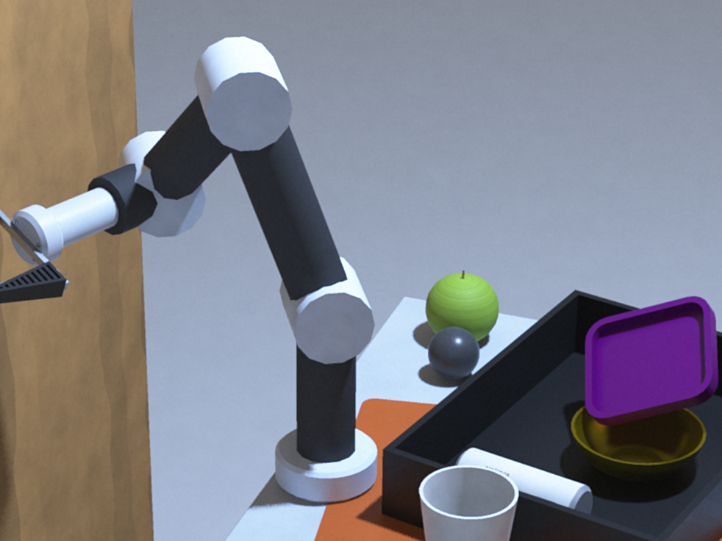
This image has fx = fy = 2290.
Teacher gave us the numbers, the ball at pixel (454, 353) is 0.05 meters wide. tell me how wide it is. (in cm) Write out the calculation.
True span = 5.0 cm (your figure)
Answer: 5.0 cm
